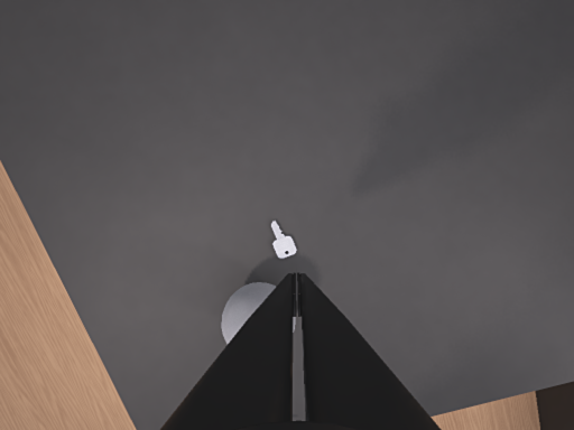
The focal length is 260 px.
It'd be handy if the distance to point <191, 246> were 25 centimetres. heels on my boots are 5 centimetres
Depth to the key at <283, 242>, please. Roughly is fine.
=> Maybe 25 centimetres.
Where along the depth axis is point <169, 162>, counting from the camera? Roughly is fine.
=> Looks like 24 centimetres.
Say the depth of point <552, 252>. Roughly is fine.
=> The depth is 26 centimetres.
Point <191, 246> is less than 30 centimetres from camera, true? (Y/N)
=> Y.
